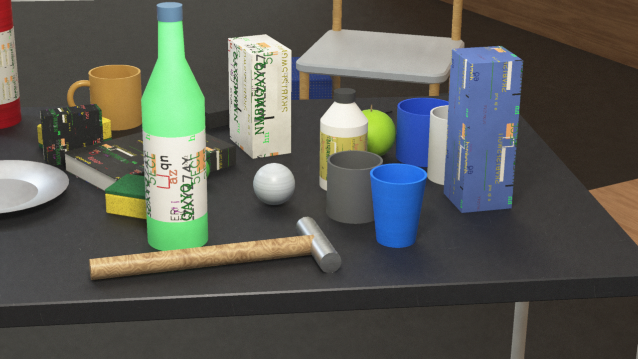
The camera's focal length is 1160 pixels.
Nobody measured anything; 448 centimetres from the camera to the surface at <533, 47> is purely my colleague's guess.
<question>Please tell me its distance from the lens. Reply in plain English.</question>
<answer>Around 528 centimetres.</answer>
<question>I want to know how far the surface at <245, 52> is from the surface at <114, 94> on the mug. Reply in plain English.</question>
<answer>It comes to 26 centimetres.</answer>
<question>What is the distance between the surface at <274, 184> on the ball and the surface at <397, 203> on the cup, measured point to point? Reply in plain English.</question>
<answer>Looks like 20 centimetres.</answer>
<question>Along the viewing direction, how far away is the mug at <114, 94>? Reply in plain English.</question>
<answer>About 183 centimetres.</answer>
